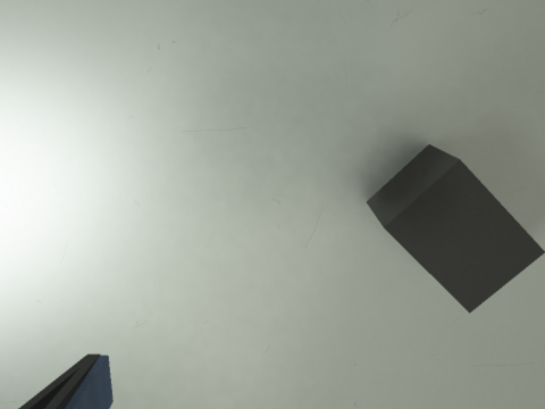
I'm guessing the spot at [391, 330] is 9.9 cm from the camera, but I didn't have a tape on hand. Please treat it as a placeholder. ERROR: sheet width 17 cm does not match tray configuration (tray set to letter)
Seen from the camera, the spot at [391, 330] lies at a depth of 20.1 cm.
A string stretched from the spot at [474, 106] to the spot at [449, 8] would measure 3.6 cm.
